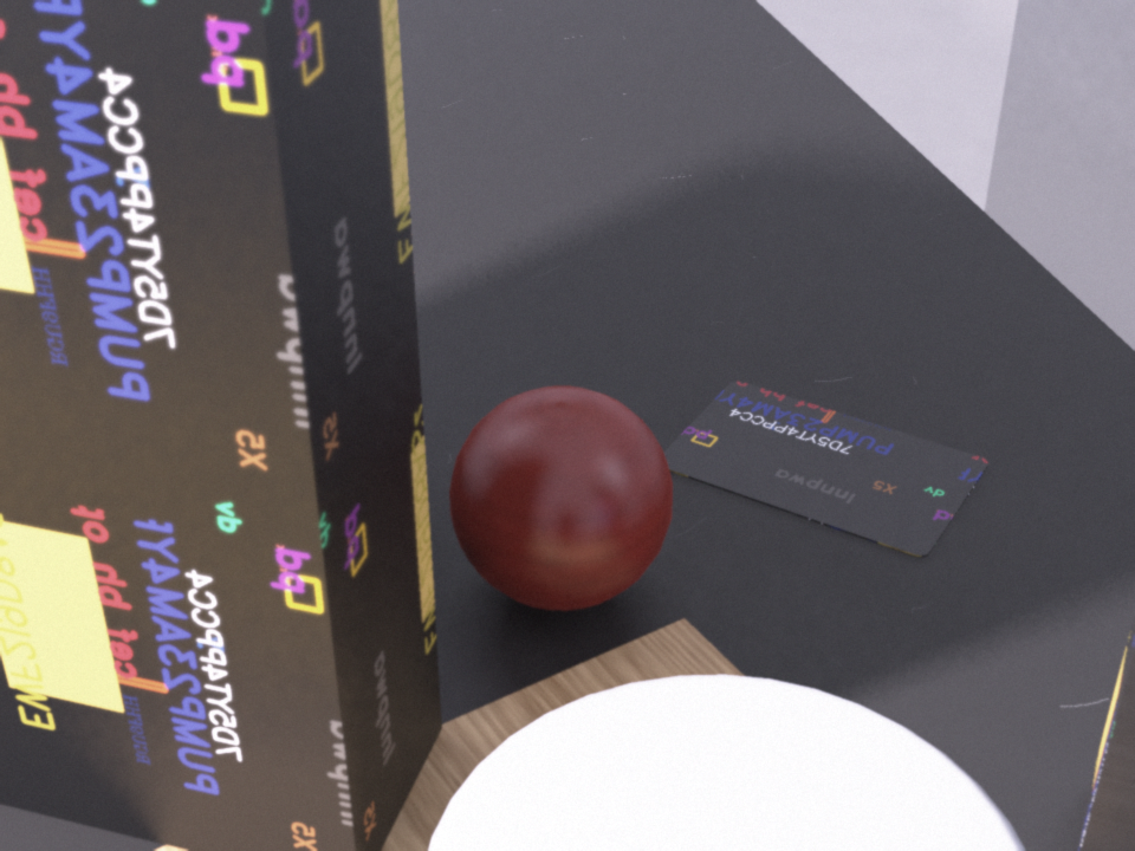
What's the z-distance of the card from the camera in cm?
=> ~48.9 cm
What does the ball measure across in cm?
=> ~5.7 cm
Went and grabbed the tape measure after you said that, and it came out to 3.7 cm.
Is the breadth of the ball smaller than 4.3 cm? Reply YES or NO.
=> YES
